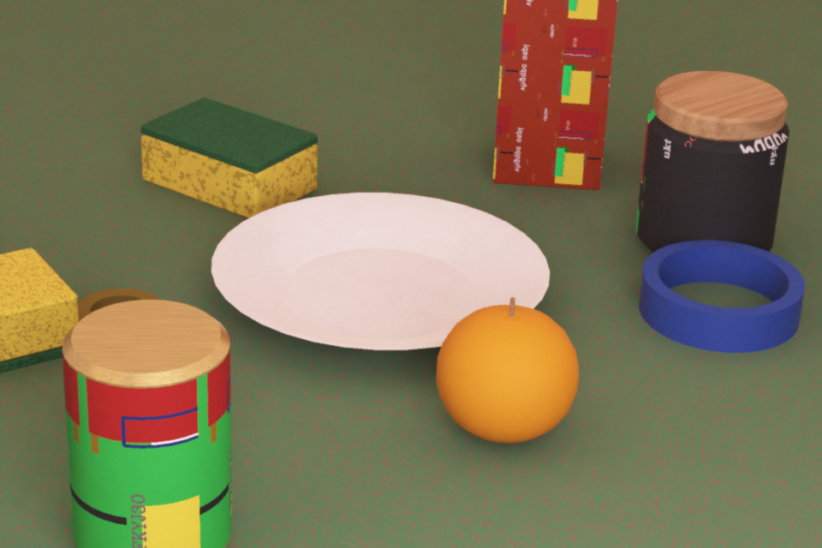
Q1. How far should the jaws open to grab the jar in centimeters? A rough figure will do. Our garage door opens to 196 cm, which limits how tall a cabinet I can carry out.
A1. 8 cm.

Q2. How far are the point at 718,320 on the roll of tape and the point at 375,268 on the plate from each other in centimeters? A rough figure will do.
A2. 21 cm.

